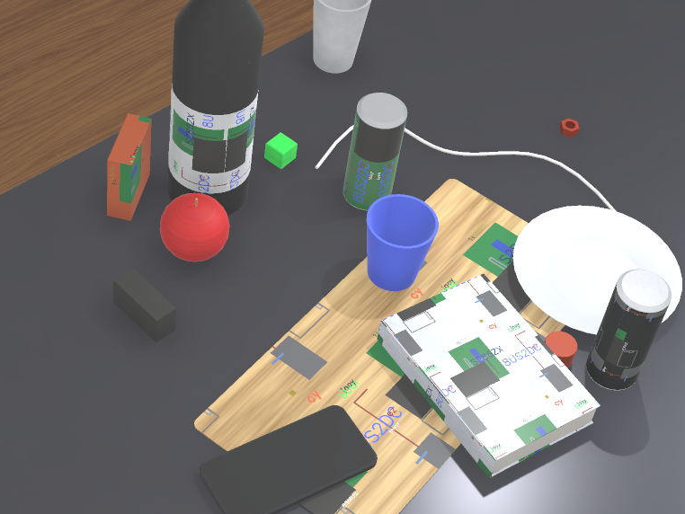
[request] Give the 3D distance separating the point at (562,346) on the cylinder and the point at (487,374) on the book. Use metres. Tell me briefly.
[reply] ~0.09 m
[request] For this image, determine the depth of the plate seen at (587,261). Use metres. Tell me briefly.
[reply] Close to 1.67 m.
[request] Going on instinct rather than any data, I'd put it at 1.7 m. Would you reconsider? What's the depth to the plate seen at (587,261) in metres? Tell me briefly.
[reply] 1.67 m from the camera.
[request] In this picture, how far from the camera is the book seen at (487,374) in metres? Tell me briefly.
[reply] About 1.53 m from the camera.
